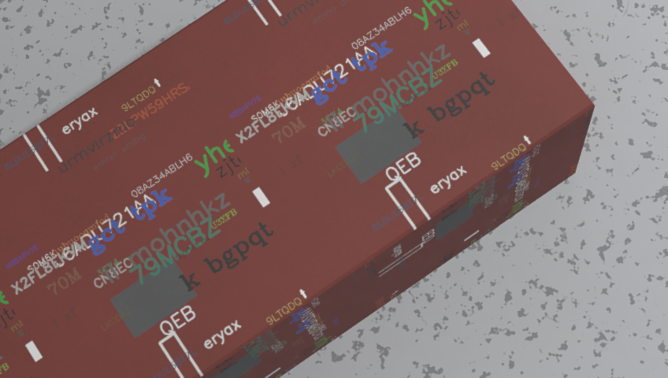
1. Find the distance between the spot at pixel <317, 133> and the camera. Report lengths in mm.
379 mm
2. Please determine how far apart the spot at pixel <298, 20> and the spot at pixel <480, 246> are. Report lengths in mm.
95 mm
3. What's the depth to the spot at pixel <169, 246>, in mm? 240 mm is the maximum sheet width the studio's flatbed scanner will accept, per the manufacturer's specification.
374 mm
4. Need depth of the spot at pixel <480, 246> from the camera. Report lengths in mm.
435 mm
